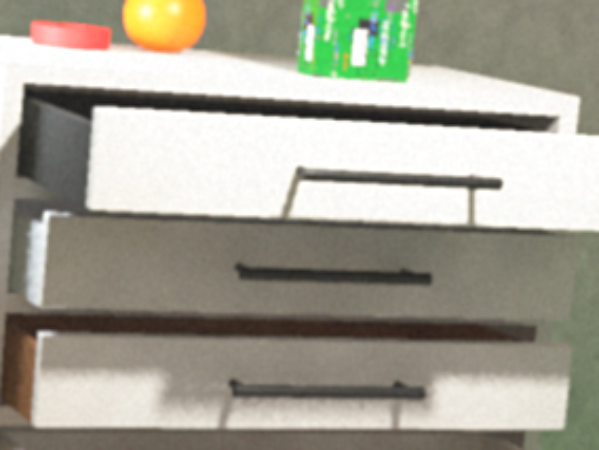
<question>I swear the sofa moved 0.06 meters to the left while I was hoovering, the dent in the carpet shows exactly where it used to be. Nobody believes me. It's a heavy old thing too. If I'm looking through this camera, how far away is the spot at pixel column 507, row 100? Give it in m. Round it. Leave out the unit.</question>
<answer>2.1</answer>
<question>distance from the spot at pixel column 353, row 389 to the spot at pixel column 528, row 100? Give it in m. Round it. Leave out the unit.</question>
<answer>0.3</answer>
